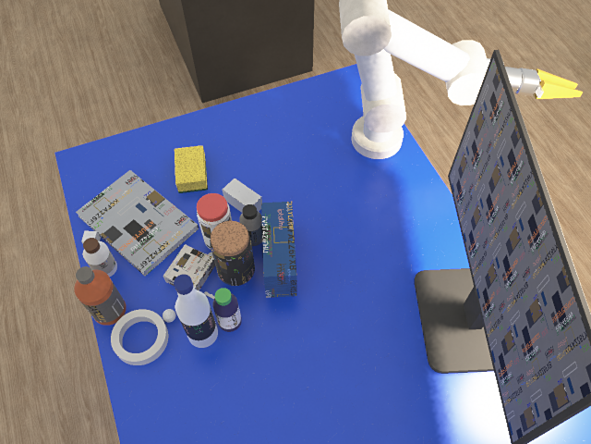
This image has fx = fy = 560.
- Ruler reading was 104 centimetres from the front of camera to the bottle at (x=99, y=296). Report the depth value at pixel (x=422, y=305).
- 114 centimetres.
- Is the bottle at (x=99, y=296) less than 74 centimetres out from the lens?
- No.
